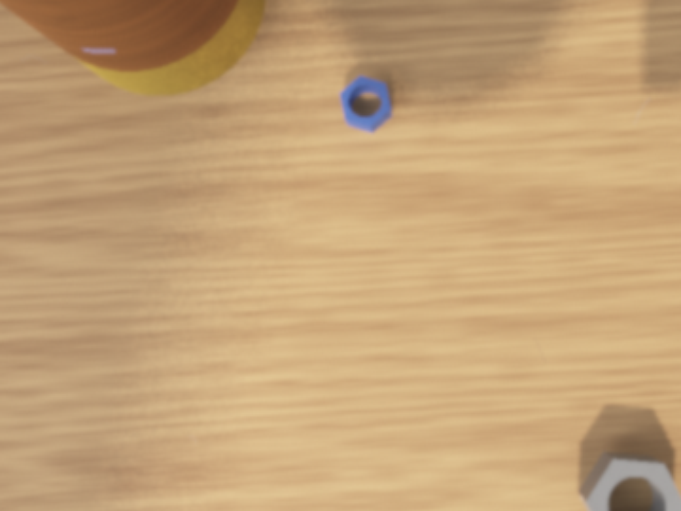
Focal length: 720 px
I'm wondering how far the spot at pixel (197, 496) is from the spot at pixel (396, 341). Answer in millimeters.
50 mm
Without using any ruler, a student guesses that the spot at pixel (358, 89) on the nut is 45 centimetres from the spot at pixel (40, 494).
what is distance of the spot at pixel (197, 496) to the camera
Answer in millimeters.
148 mm
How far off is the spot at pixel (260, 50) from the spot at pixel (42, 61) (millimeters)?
48 mm
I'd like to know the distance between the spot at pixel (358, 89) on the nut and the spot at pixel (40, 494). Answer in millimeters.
104 mm
